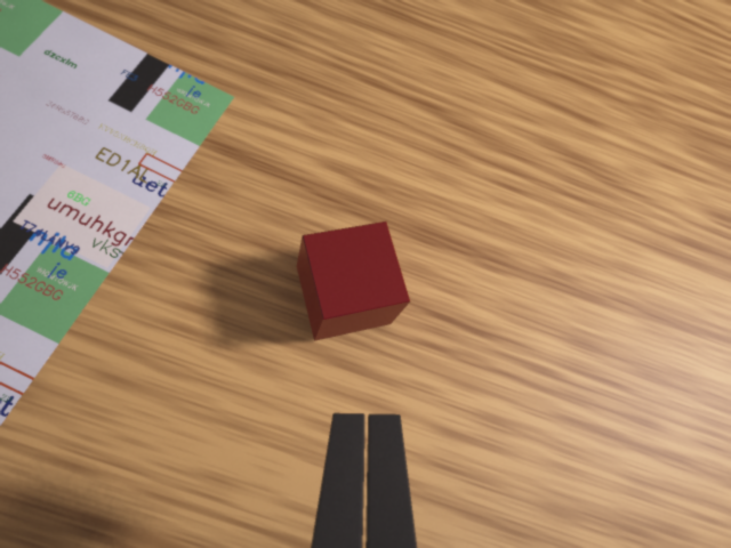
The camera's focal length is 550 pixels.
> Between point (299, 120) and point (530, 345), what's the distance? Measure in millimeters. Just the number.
137
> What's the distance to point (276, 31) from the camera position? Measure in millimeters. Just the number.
254
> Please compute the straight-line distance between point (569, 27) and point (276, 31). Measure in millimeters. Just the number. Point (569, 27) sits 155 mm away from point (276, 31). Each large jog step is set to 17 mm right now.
155
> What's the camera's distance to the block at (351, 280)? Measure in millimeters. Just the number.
184
